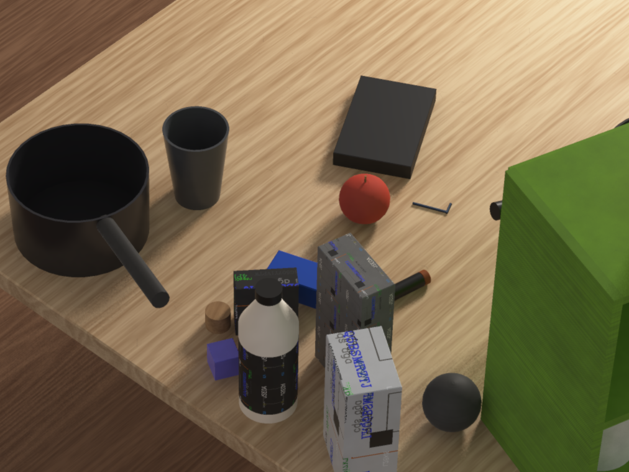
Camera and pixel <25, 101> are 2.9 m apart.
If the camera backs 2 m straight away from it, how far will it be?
4.9 m
